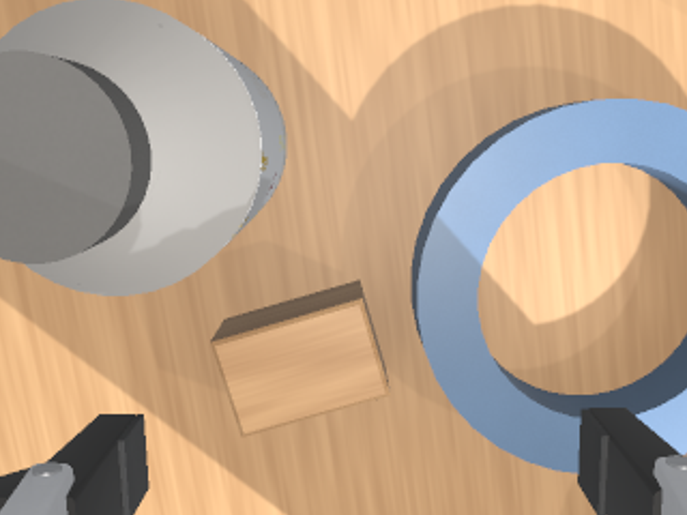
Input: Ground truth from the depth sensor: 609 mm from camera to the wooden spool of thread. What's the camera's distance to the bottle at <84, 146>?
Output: ~122 mm
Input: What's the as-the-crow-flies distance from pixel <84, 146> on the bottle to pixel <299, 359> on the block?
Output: ~128 mm
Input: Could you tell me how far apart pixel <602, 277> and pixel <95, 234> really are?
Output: ~188 mm
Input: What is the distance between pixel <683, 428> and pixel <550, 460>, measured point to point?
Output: ~41 mm
